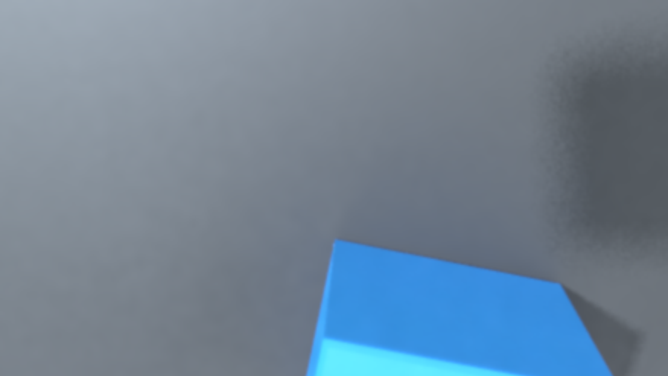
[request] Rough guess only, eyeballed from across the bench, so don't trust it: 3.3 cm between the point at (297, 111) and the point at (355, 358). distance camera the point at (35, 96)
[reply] 11.3 cm.
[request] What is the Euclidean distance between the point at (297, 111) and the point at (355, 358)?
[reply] 3.9 cm.
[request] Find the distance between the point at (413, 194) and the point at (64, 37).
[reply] 5 cm.
